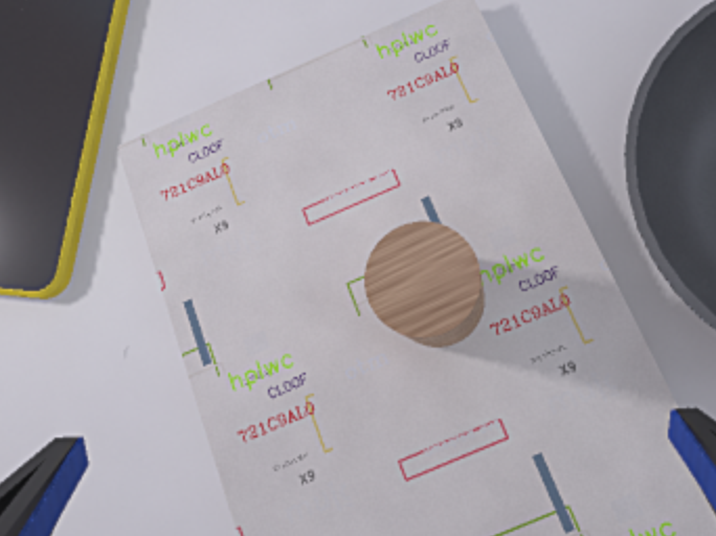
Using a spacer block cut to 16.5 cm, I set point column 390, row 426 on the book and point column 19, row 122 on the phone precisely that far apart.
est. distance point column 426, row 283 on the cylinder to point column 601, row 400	6.6 cm
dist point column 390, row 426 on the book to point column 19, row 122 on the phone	16.5 cm
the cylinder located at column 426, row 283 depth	16.7 cm
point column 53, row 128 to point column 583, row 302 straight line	18.5 cm
